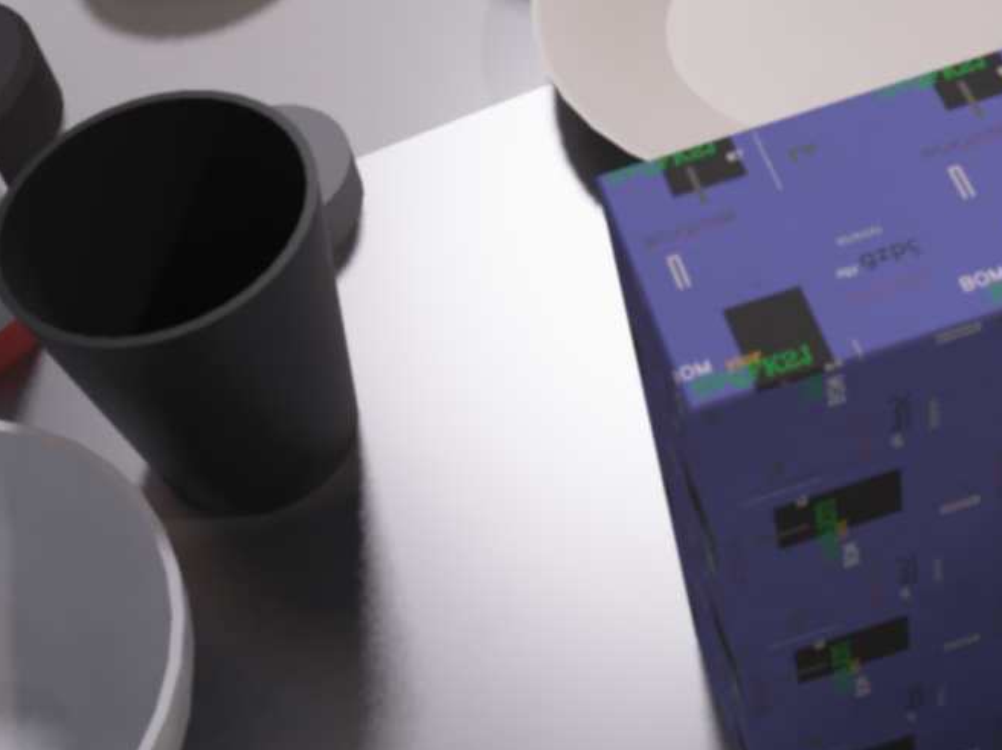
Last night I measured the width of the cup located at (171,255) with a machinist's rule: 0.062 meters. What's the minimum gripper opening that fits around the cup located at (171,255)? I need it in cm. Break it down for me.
True span = 6.2 cm, as given
There's nothing to calculate: the width is 6.2 cm.
